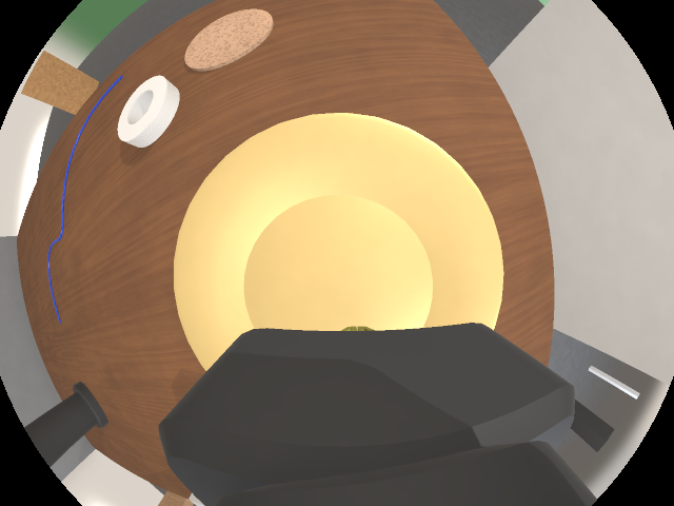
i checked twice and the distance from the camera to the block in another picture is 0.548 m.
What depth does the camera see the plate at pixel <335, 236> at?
0.121 m
